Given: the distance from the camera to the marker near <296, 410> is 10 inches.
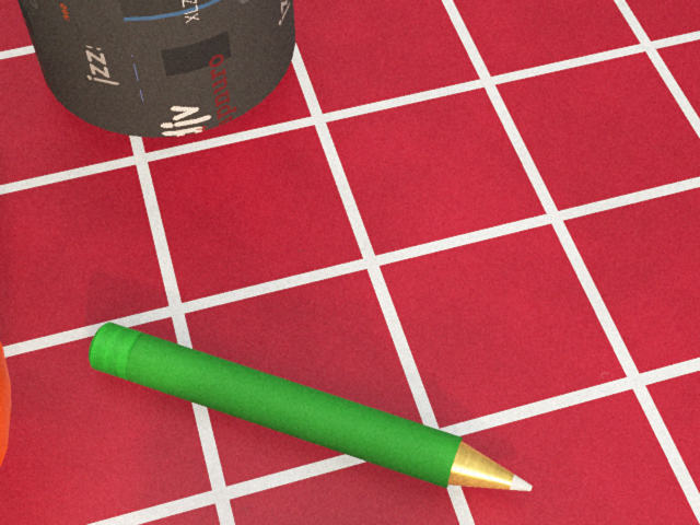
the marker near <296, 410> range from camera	10 inches
